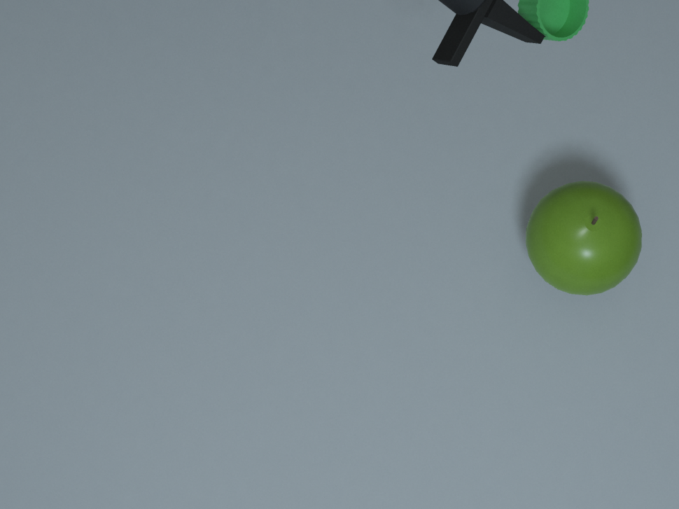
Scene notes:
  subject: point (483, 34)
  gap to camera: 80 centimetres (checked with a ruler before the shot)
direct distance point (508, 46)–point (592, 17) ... 7 centimetres.
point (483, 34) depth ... 80 centimetres.
